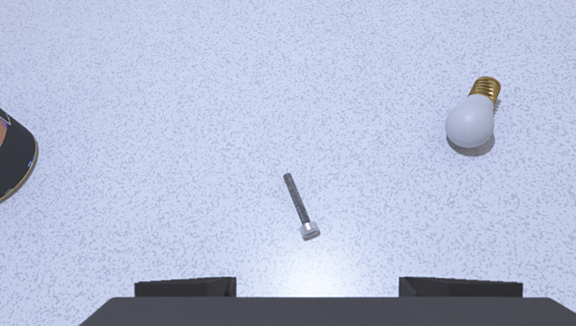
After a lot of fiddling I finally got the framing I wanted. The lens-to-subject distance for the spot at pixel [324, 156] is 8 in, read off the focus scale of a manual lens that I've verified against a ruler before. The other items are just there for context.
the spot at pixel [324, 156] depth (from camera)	8 in
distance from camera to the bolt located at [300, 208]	7 in
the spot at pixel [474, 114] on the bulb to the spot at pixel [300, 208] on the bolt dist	3 in
